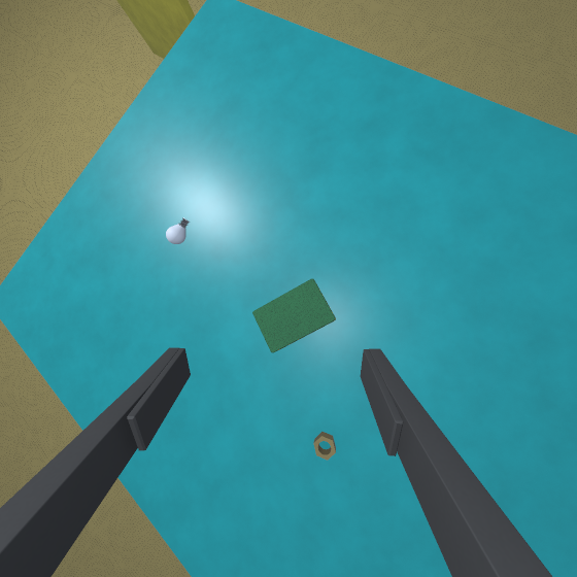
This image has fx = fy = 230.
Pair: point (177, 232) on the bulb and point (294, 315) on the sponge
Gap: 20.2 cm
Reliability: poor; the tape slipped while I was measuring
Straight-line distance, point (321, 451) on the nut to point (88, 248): 54.5 cm.
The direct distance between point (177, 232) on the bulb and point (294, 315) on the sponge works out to 23.9 cm.
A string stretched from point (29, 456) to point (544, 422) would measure 201.6 cm.
